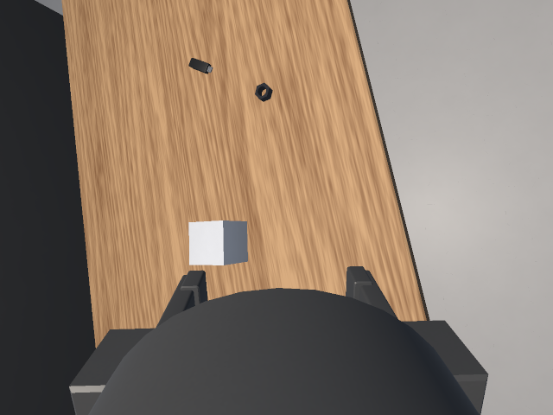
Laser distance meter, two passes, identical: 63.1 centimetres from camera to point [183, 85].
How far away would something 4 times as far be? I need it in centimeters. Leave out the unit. 252.4
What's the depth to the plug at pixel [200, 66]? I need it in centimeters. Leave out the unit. 60.2
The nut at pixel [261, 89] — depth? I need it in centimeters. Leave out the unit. 54.5
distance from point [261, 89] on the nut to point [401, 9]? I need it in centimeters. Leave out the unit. 94.6
